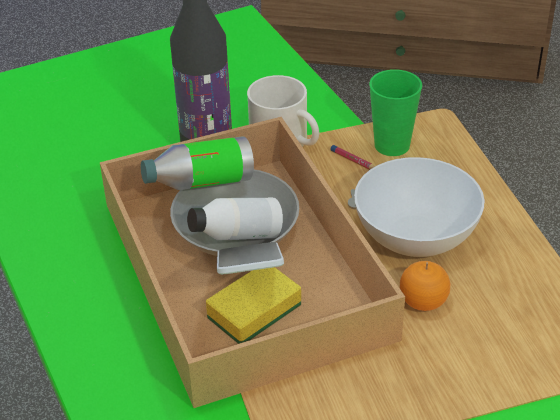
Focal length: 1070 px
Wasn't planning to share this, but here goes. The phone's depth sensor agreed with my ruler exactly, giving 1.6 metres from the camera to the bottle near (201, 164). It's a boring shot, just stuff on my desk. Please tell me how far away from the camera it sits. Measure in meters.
1.6 metres.
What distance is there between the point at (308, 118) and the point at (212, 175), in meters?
0.2 metres.
